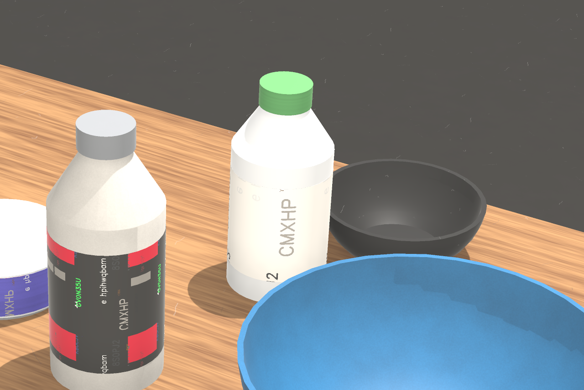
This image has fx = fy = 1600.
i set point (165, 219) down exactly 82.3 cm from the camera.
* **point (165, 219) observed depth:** 82.3 cm
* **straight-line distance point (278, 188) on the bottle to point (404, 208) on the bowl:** 14.4 cm
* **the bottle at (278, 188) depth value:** 89.3 cm
